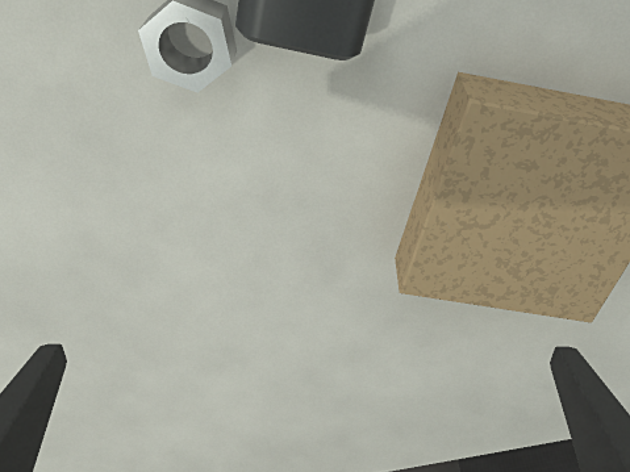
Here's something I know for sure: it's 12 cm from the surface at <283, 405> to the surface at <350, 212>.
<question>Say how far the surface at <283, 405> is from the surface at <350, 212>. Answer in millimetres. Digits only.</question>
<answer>120</answer>
